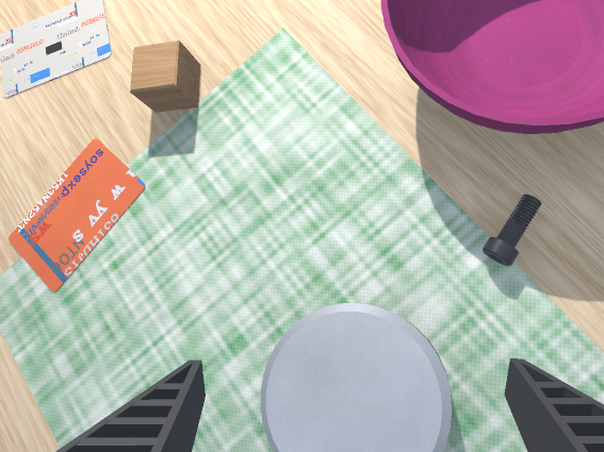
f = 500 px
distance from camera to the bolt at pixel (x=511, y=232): 23.5 cm
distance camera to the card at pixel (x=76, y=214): 31.6 cm
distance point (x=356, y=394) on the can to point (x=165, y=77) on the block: 20 cm
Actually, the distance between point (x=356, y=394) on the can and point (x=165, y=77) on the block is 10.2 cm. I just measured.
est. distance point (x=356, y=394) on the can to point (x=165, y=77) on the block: 10.2 cm
